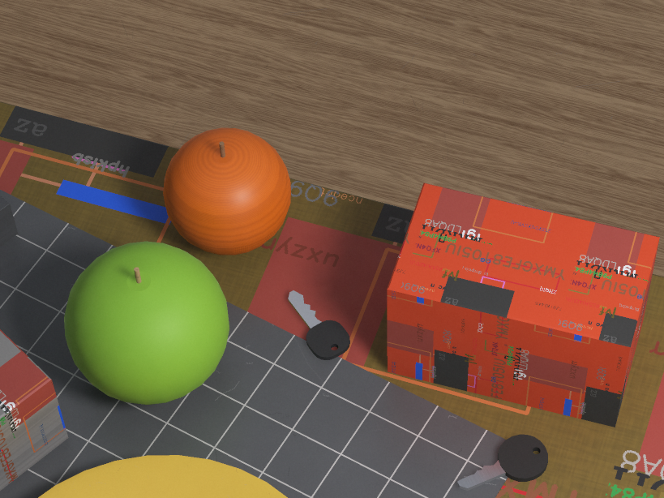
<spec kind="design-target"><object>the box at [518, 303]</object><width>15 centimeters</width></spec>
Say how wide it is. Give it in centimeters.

12.2

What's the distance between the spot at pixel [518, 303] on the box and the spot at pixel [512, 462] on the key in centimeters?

8.7

